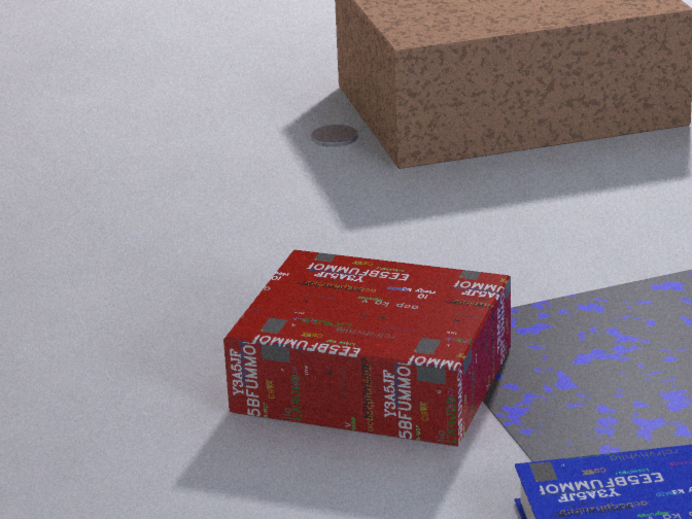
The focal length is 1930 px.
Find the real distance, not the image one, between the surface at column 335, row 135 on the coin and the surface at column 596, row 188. 12.6 cm
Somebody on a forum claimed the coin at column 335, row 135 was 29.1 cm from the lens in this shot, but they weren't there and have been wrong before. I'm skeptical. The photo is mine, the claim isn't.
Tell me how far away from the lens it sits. 87.1 cm
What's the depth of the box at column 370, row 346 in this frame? 64.1 cm
